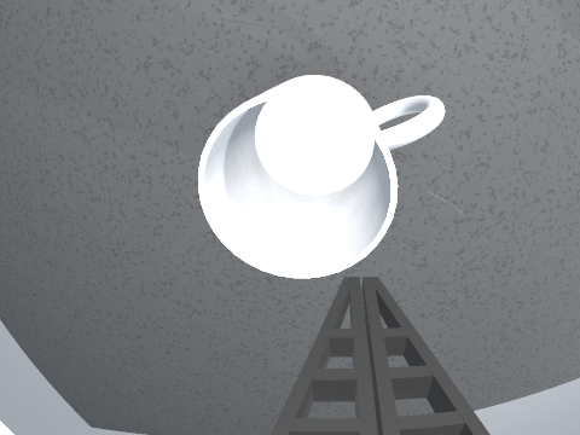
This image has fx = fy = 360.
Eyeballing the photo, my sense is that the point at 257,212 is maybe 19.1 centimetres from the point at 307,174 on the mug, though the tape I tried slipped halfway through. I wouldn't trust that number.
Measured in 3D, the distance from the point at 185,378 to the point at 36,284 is 22 centimetres.
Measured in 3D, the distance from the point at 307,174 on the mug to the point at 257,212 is 6.1 centimetres.
